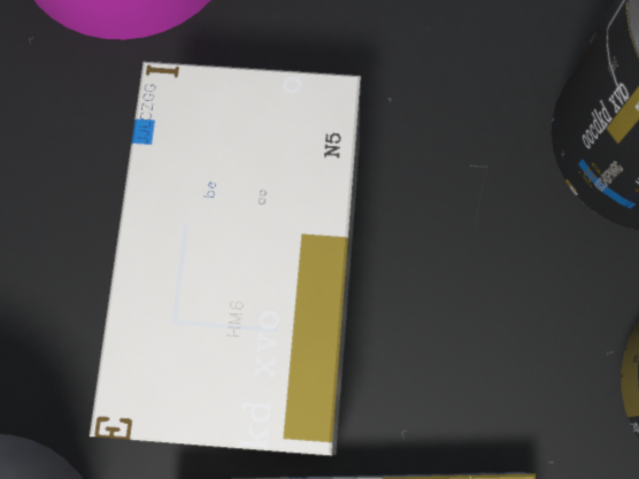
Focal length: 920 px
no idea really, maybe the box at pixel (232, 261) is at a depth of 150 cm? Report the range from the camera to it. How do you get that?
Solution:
True size ~ 6.8 cm
Endpoints: (118, 248), (349, 265)
Apparent size = sqrt((349 - 118)**2 + (265 - 248)**2) = 232 px
Depth = focal length * true size / apparent size = 920 * 6.8 / 232 = 27.0 cm
